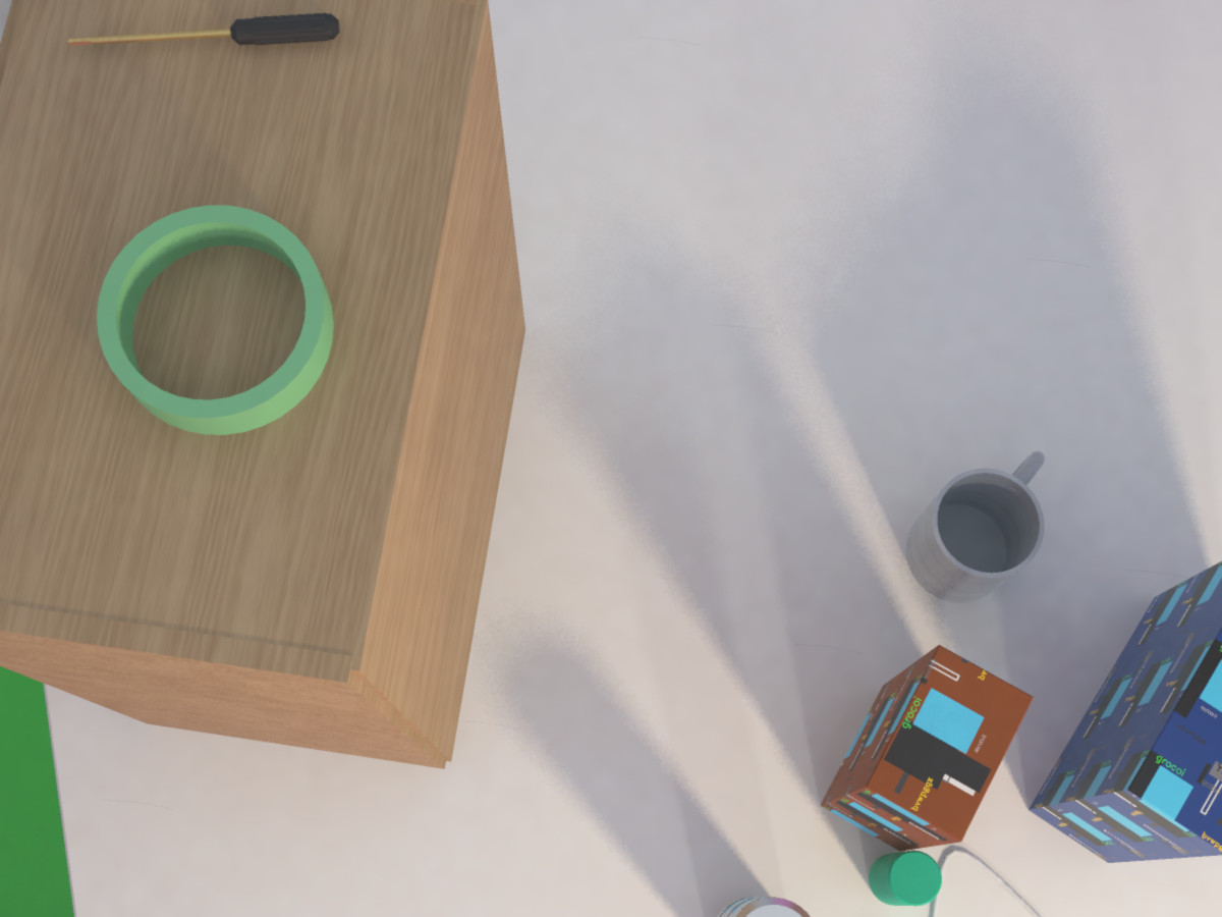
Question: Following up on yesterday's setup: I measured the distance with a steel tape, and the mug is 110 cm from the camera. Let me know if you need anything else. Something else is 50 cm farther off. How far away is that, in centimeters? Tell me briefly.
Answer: That comes to 160 cm.

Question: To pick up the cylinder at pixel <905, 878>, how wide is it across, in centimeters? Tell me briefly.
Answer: 3.1 cm

